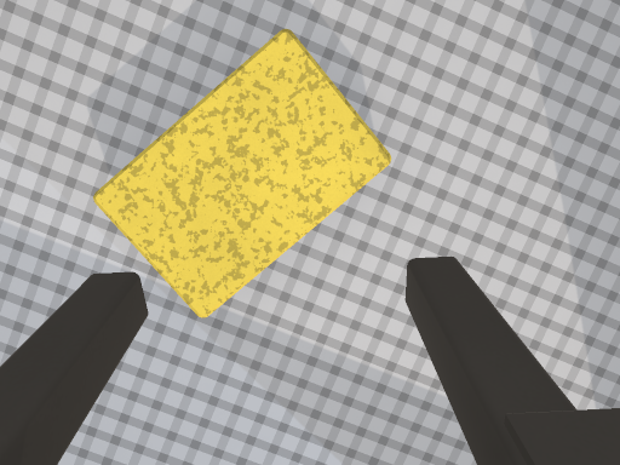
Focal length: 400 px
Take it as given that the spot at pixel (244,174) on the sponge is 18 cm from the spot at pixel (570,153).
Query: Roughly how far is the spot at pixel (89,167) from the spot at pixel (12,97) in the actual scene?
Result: About 5.2 cm.
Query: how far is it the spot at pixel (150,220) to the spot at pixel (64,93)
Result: About 8.9 cm.
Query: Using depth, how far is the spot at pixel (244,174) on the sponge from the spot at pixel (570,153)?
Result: 18 cm.
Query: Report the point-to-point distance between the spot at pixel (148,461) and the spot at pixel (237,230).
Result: About 15.4 cm.
